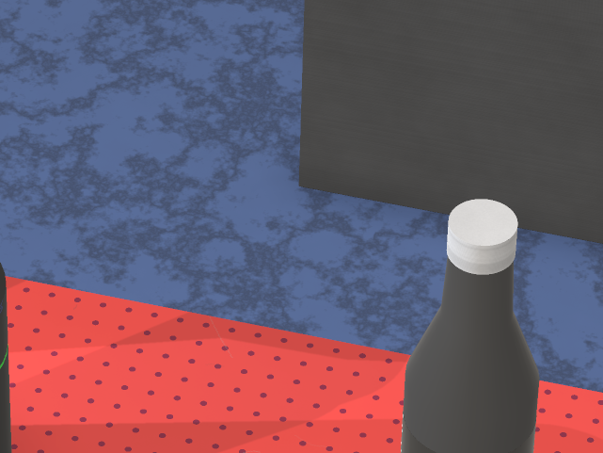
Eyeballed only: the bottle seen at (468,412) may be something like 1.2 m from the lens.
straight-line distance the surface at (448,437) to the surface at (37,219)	1.6 m
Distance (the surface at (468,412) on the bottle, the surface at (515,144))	1.5 m
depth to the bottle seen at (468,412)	1.9 m
